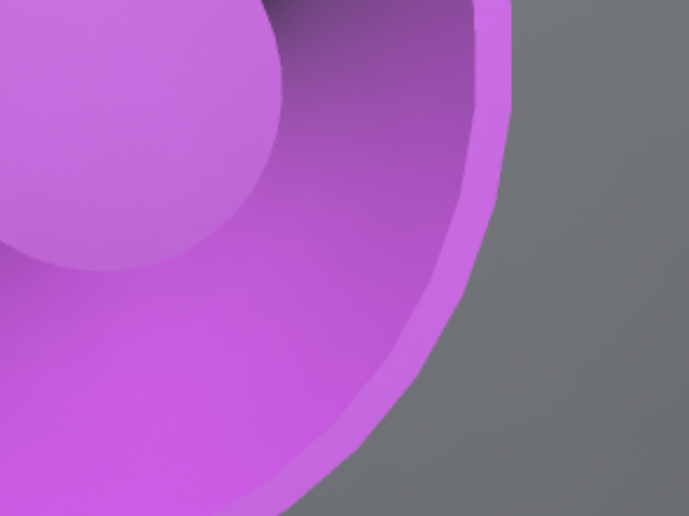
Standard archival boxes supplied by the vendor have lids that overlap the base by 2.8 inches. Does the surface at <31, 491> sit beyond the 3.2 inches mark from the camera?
yep

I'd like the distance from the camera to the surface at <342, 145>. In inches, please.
About 6.2 inches from the camera.

